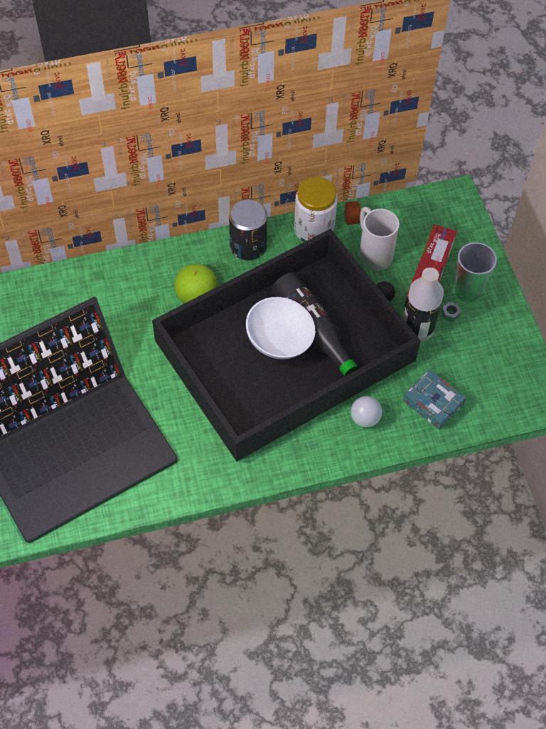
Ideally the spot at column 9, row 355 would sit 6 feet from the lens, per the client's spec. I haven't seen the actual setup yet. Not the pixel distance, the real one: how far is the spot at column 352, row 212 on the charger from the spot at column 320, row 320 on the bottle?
The Euclidean distance from the spot at column 352, row 212 on the charger to the spot at column 320, row 320 on the bottle measures 1 foot.

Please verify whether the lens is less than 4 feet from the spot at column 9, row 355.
no

